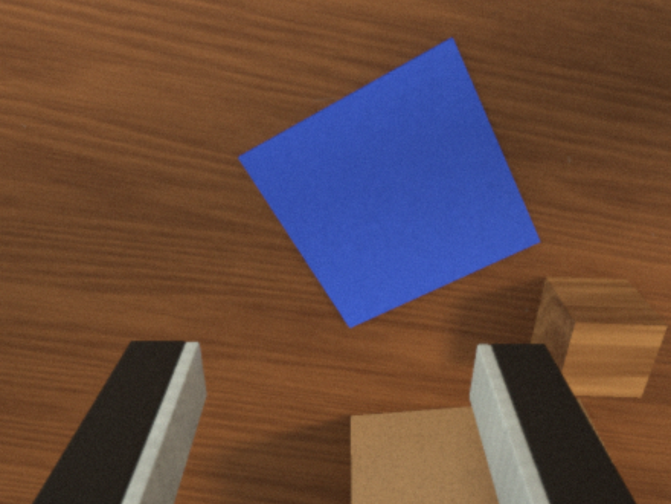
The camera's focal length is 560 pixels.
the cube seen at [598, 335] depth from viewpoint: 7.8 in
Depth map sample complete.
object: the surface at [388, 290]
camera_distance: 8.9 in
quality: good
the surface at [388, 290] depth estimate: 8.9 in
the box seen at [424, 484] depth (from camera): 8.6 in
